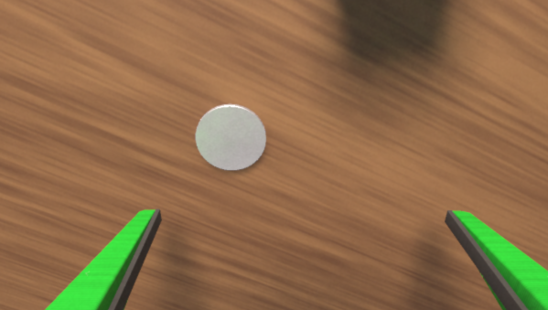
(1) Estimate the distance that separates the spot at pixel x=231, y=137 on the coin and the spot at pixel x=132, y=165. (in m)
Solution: 0.037m
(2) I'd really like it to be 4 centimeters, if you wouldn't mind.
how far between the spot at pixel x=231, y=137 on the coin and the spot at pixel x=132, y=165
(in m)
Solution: 0.037m
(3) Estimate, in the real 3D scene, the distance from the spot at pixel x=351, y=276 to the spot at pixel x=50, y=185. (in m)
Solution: 0.121m
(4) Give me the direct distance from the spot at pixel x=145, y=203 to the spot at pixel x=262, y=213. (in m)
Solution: 0.043m
